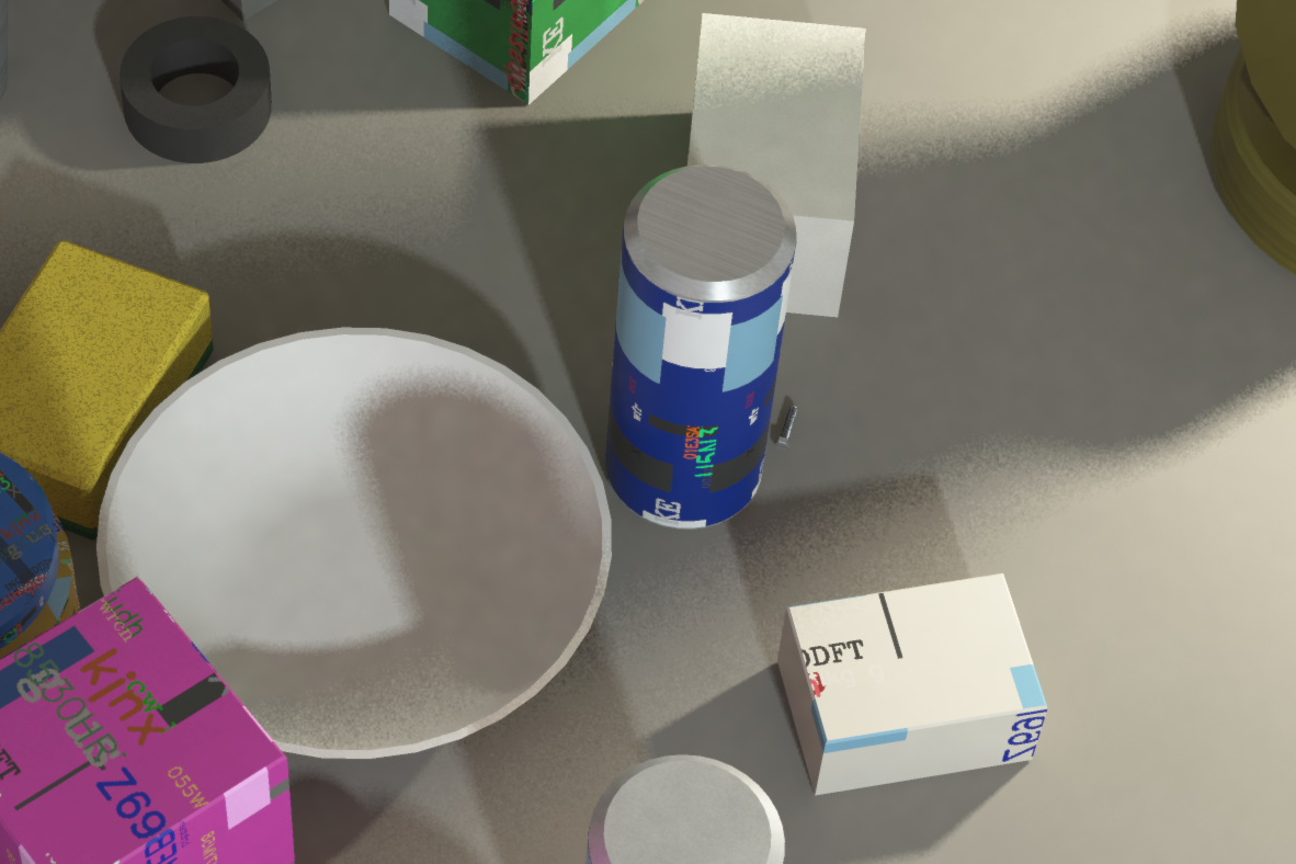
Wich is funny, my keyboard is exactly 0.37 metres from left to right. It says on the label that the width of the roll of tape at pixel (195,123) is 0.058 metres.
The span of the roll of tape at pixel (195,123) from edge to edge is 0.058 metres.
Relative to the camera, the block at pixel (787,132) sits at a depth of 1.222 metres.
